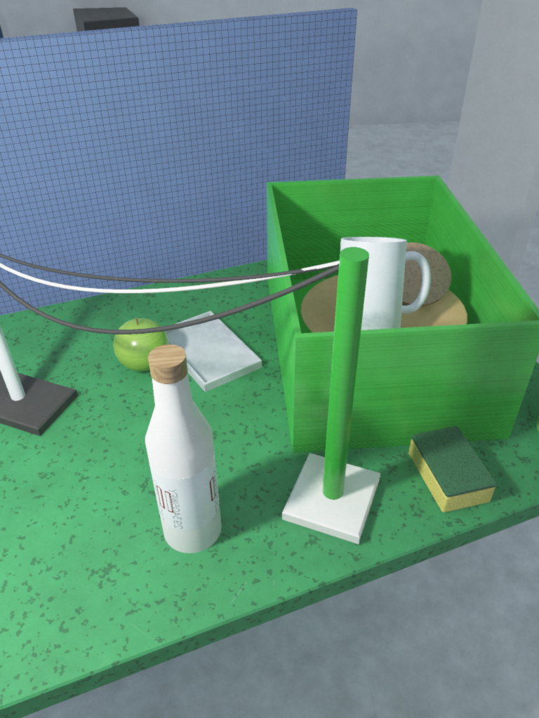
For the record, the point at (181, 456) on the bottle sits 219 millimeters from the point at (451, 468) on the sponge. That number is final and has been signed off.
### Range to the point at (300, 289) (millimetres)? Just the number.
708

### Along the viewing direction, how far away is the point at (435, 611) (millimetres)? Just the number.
865

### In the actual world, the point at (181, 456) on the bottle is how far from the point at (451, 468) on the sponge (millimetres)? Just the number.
219

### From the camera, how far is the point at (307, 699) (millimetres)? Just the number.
775

